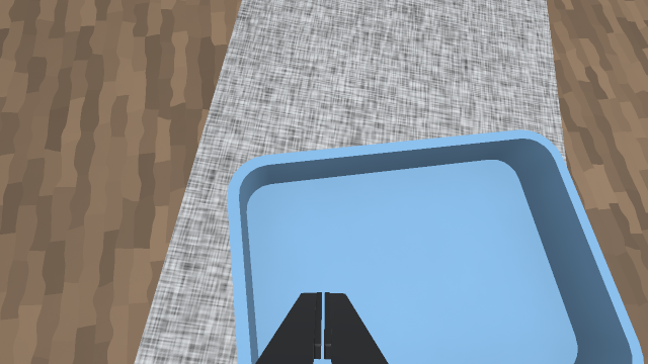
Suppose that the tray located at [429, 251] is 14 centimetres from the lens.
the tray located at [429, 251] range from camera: 14 centimetres
